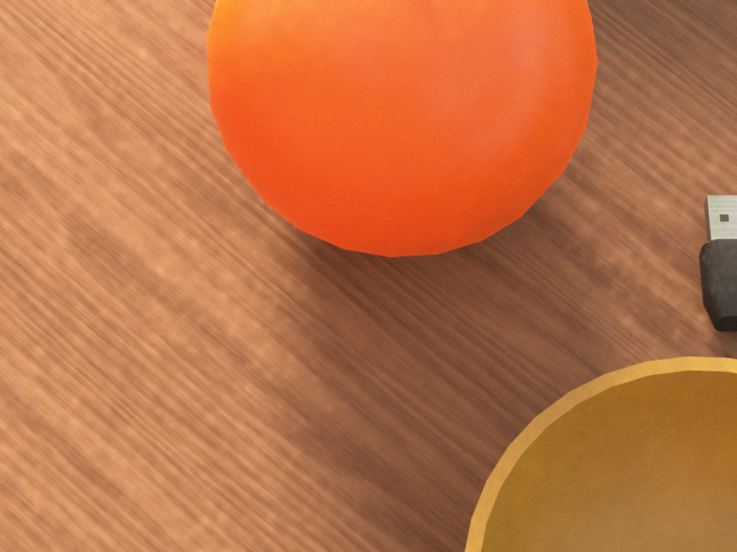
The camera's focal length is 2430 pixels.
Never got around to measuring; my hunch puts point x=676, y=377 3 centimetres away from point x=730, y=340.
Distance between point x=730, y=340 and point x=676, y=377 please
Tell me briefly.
Approximately 4 centimetres.
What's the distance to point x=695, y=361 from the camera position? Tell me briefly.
Roughly 48.1 centimetres.
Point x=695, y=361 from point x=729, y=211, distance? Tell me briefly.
Close to 5.4 centimetres.
